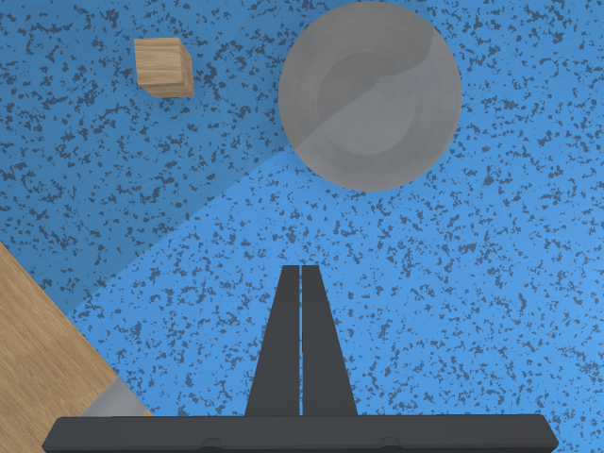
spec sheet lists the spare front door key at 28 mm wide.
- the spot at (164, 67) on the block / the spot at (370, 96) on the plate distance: 195 mm
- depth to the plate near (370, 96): 333 mm
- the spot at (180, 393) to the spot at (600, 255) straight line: 479 mm
